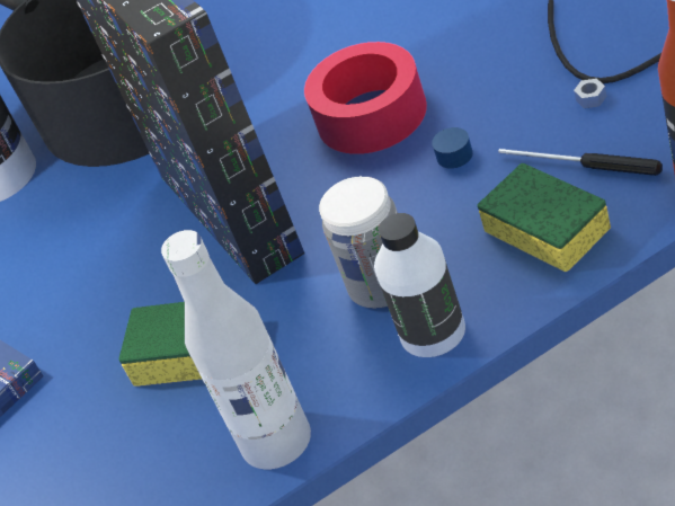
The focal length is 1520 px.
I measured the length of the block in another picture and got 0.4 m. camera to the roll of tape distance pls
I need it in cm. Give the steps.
True size: about 10.7 cm
Endpoints: (313, 117), (418, 78)
Apparent size = sqrt((418 - 313)^2 + (117 - 78)^2) = 112 px
Depth = focal length * true size / apparent size = 1520 * 10.7 / 112 = 145.2 cm
